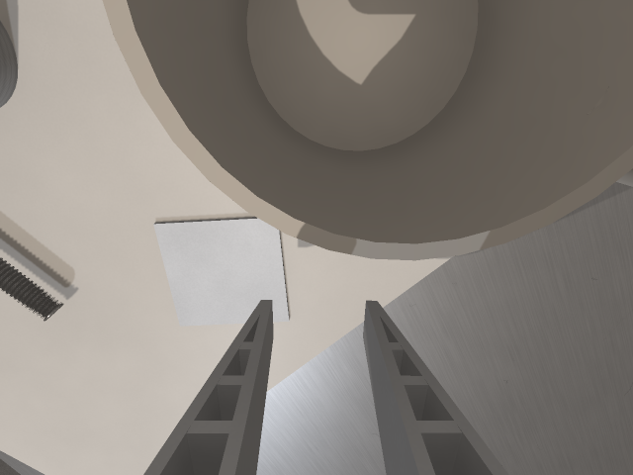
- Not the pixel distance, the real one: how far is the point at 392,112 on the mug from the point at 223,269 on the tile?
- 9.5 centimetres
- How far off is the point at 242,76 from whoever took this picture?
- 10.2 centimetres
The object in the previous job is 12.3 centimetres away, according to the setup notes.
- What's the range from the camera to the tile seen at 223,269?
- 15.7 centimetres
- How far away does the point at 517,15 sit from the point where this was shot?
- 9.4 centimetres
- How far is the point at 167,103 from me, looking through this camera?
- 4.9 centimetres
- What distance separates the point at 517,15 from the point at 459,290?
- 11 centimetres
